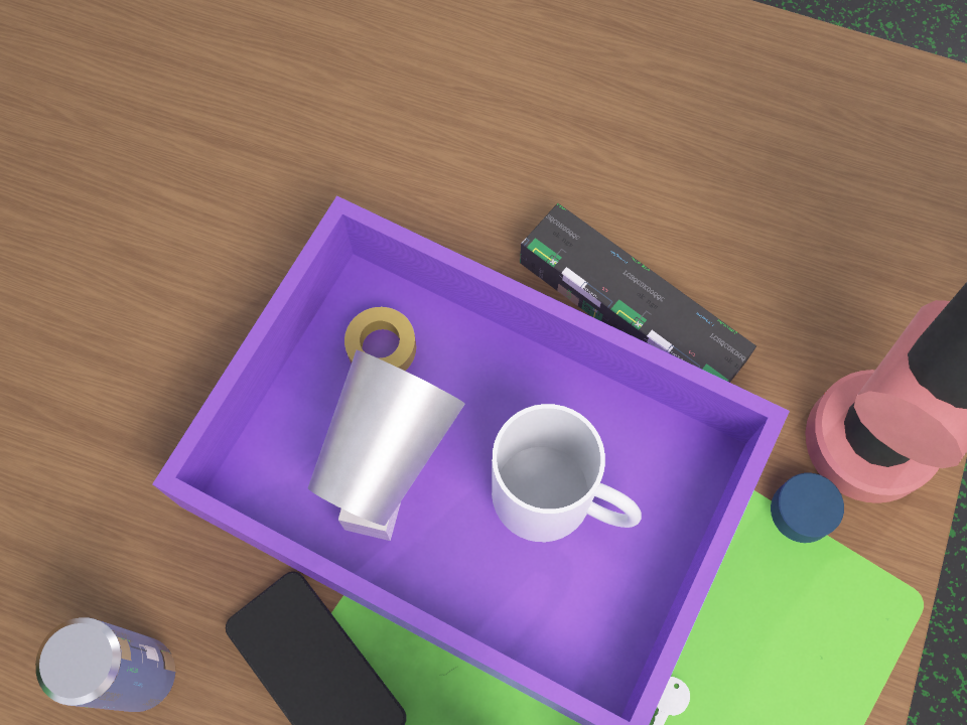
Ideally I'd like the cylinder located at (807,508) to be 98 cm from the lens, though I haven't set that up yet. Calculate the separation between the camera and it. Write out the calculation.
Real size ≈ 5.4 cm
Endpoints: (782, 533), (832, 482)
Apparent size = √((832 − 782)² + (533 − 482)²) = 71 px
Focal length ≈ 1080 px
Depth = focal length × real size ÷ apparent size = 1080 × 5.4 ÷ 71 = 82.1 cm
